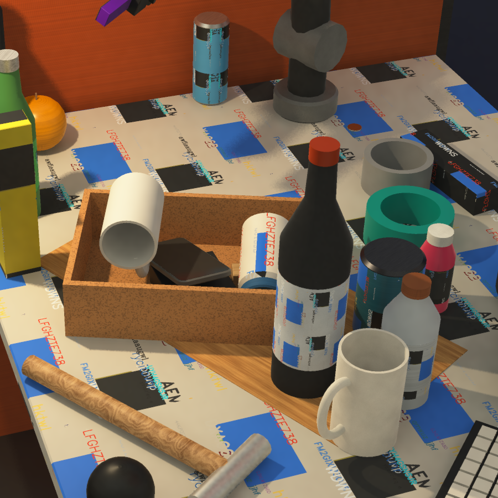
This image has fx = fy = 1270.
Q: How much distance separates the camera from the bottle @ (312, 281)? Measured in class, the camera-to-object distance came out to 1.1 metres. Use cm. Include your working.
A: Distance from the camera = 110.0 cm (given)
Answer: 110.0 cm
